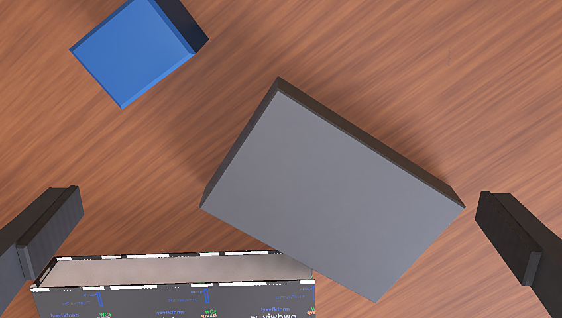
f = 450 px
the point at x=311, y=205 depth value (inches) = 8
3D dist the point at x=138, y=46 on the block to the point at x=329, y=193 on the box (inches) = 4
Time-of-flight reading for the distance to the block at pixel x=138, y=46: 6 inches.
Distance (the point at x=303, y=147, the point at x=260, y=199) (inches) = 1
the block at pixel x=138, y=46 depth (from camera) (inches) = 6
